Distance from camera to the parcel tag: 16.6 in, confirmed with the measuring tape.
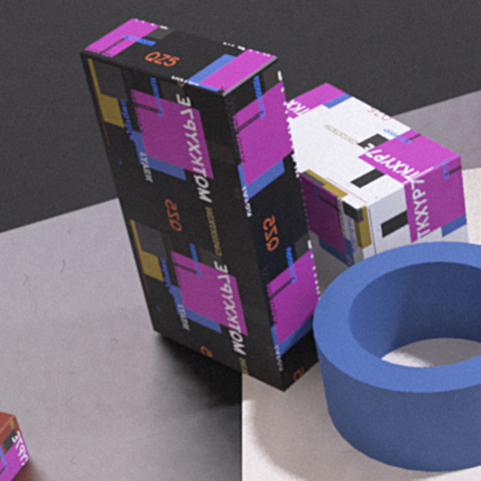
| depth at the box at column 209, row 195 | 25.2 in |
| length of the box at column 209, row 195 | 7.1 in |
